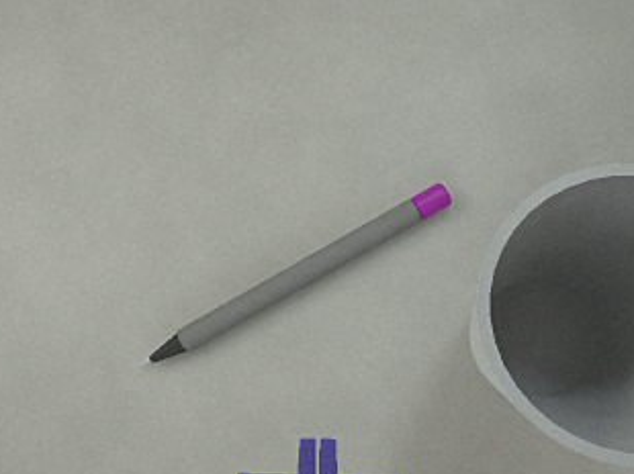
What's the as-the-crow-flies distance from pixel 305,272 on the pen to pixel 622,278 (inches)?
4.4 inches

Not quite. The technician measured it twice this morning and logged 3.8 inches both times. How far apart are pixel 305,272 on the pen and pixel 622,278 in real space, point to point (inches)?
3.8 inches

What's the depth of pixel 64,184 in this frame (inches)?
9.8 inches

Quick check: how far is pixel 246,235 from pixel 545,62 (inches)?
4.9 inches

